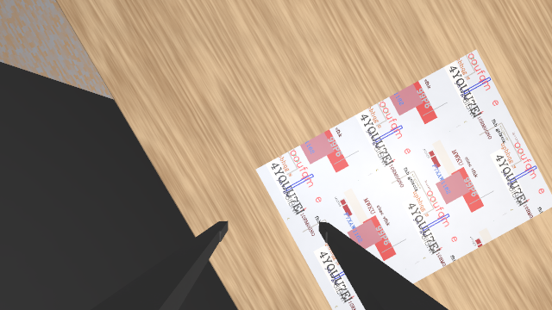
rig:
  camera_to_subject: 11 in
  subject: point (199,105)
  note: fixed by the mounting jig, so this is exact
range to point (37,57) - 51 in.
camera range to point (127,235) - 22 in.
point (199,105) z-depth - 11 in.
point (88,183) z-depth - 21 in.
